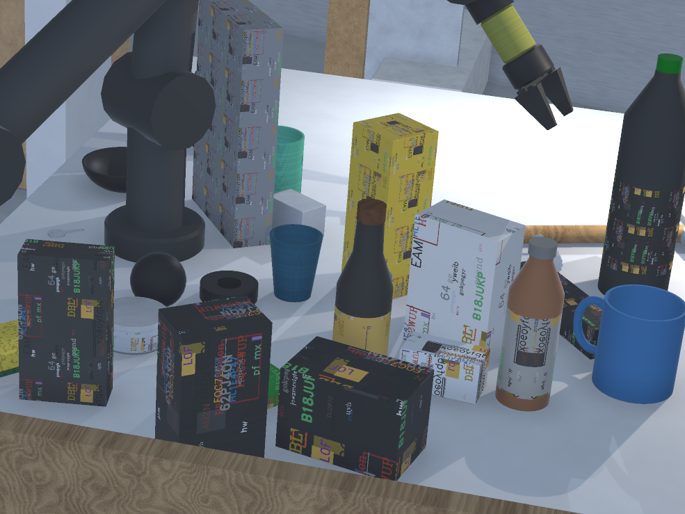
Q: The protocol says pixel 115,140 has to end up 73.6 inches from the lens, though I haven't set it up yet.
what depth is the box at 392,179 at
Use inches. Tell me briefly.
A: The depth is 73.8 inches.
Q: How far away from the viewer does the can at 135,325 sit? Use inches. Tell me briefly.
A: Looks like 69.5 inches.
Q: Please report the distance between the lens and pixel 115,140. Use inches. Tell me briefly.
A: Its depth is about 93.7 inches.
